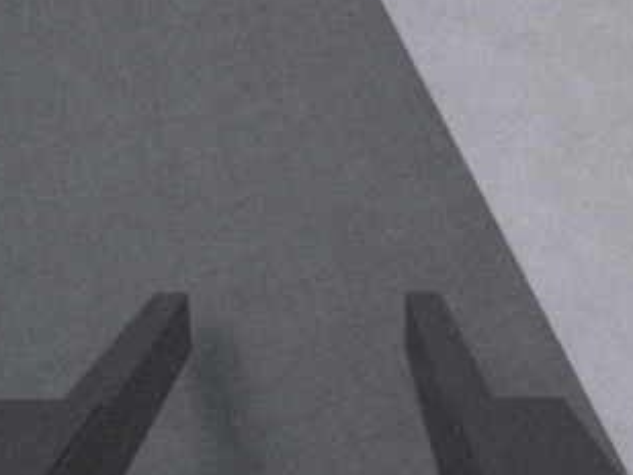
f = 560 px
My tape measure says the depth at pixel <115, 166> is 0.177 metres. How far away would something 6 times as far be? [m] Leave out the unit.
1.062

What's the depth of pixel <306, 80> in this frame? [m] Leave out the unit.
0.18

